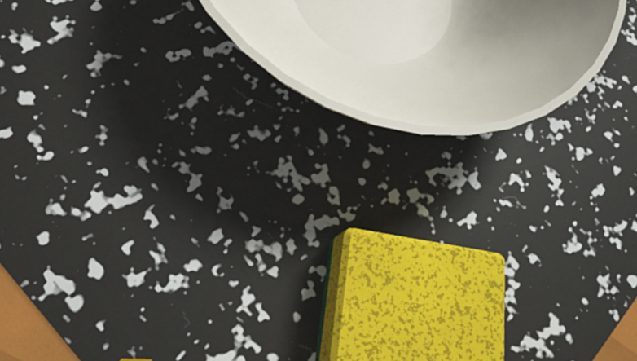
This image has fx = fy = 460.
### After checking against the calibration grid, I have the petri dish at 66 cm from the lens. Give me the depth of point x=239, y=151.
18.7 cm

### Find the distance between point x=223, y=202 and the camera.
18.1 cm

